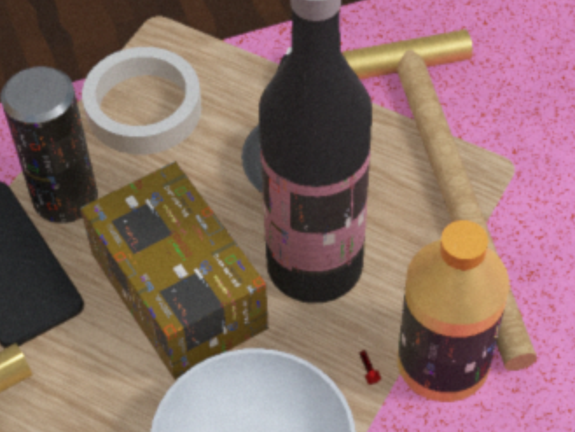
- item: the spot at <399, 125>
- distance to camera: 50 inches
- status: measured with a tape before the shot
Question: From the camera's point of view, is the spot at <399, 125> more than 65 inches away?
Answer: No.

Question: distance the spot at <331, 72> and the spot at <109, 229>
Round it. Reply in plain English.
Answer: The spot at <331, 72> and the spot at <109, 229> are 11 inches apart.

